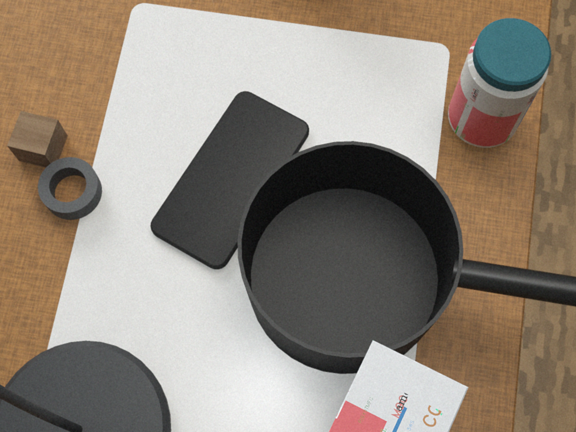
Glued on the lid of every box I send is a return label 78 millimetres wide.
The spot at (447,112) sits 802 millimetres from the camera.
